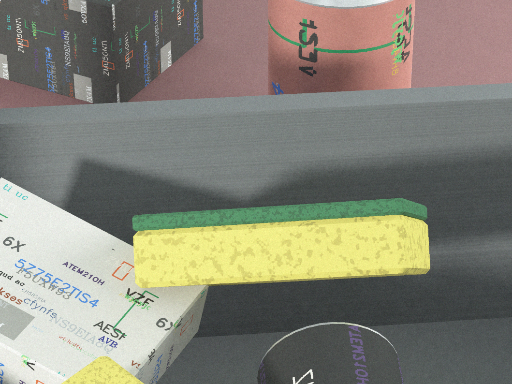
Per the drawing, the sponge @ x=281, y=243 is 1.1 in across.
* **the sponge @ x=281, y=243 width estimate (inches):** 1.1
